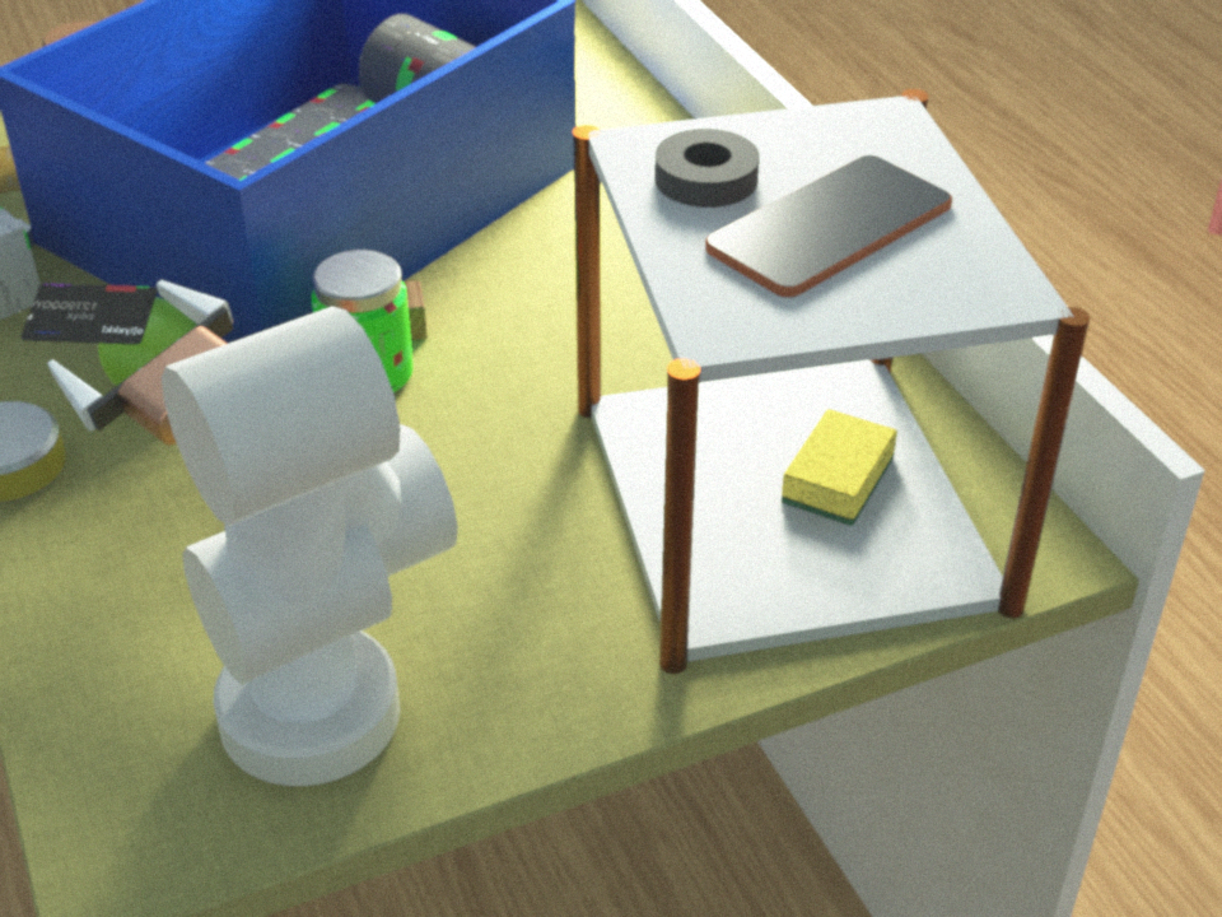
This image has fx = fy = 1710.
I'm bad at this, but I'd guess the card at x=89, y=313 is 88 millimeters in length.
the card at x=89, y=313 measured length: 85 millimeters
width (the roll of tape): 68 millimeters
